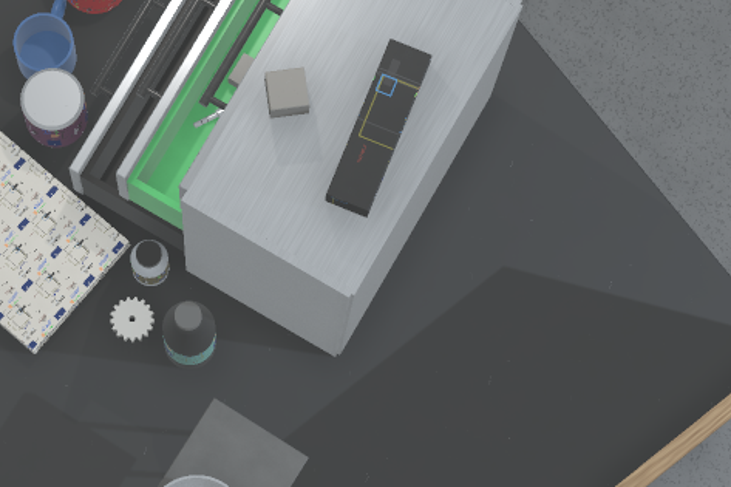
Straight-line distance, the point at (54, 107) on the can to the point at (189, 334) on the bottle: 0.33 m.
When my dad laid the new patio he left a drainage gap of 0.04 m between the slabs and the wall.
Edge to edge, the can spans 0.07 m.
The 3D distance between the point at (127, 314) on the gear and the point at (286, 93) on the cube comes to 0.54 m.
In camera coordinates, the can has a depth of 3.95 m.
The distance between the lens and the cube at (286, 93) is 3.55 m.
